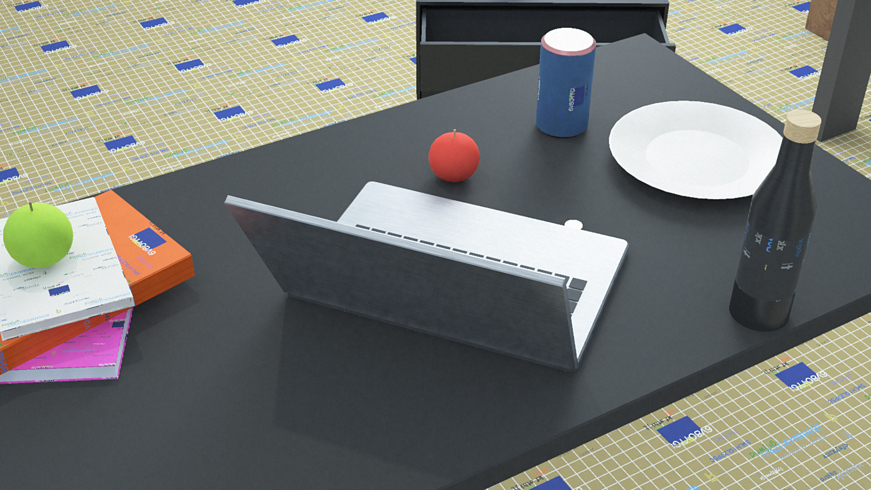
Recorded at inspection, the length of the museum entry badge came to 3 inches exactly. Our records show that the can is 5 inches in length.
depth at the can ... 52 inches
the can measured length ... 5 inches
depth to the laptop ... 38 inches
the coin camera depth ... 49 inches
